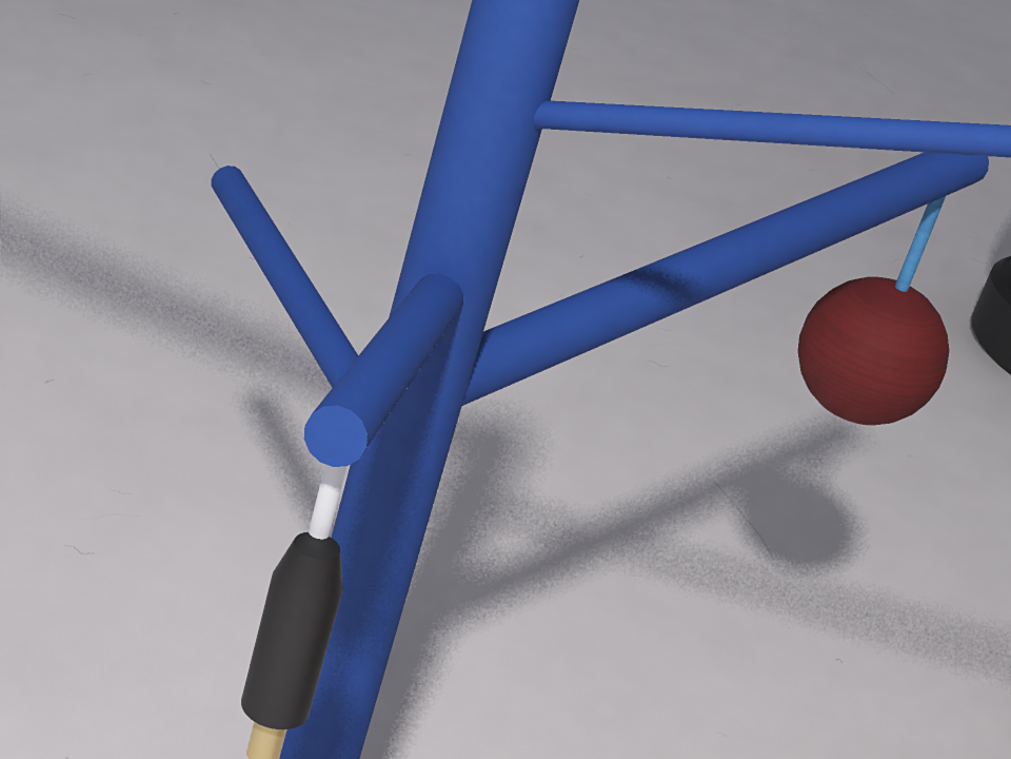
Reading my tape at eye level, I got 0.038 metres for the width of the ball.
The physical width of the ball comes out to 0.038 metres.
